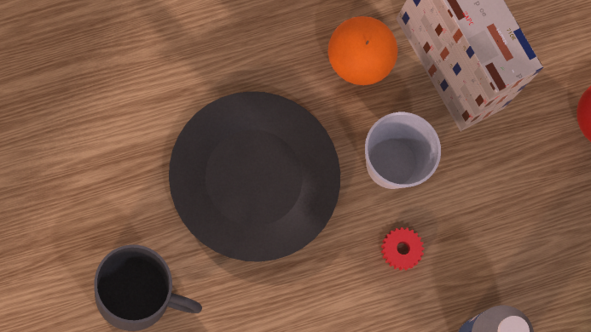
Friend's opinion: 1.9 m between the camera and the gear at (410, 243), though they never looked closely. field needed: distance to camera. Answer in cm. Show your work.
True size ~ 4.6 cm
Endpoints: (387, 234), (417, 263)
Size in the image = sqrt((417 - 387)**2 + (263 - 234)**2) = 42 px
Focal length ~ 2080 px
Distance = focal length * true size / size in the image = 2080 * 4.6 / 42 = 227.8 cm
